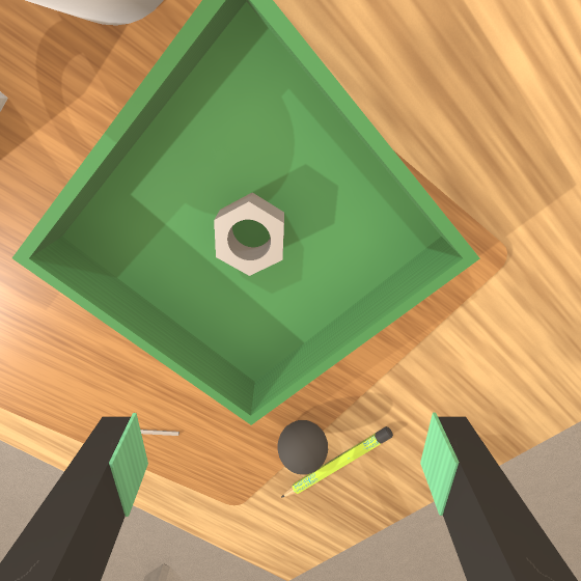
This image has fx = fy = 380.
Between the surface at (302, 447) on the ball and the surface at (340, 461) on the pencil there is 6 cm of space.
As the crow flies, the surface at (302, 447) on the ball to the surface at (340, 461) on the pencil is 6 cm.
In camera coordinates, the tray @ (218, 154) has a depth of 18.8 cm.
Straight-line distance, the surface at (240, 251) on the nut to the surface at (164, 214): 4.5 cm.
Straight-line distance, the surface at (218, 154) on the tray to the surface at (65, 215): 7.7 cm.
